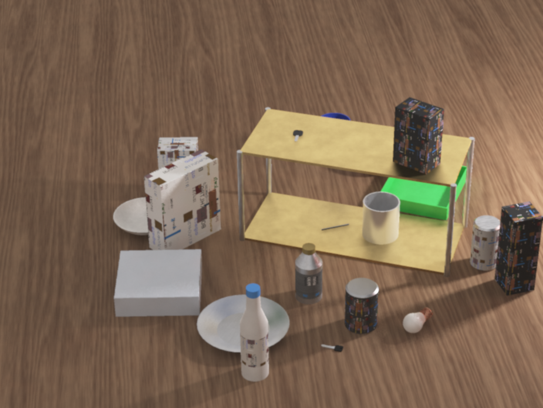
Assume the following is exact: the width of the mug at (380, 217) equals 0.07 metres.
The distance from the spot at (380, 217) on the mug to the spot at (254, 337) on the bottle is 0.47 metres.
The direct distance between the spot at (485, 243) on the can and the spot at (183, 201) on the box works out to 0.58 metres.
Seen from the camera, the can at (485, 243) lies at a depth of 2.52 metres.
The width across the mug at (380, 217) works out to 0.07 metres.
